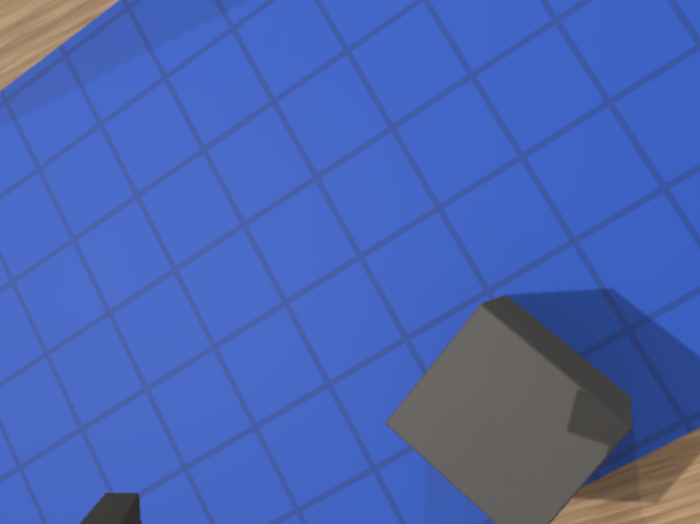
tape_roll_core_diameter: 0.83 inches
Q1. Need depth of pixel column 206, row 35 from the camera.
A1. 10.7 inches

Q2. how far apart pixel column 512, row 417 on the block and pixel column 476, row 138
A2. 3.5 inches

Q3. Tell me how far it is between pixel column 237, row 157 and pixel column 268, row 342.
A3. 2.4 inches

